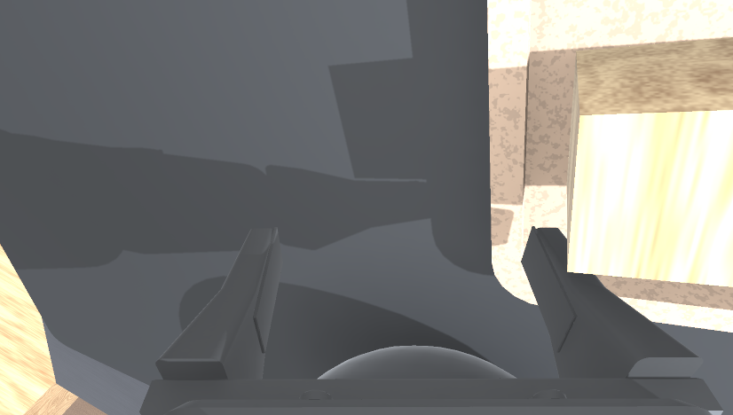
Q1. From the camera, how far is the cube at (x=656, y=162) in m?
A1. 0.072 m

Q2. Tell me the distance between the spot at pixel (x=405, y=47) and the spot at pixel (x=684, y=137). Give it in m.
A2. 0.067 m

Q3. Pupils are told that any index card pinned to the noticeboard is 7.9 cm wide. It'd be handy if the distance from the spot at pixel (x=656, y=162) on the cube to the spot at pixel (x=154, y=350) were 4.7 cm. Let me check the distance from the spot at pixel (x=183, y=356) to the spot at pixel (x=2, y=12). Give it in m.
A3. 0.164 m

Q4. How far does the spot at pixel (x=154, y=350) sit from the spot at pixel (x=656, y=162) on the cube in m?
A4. 0.299 m

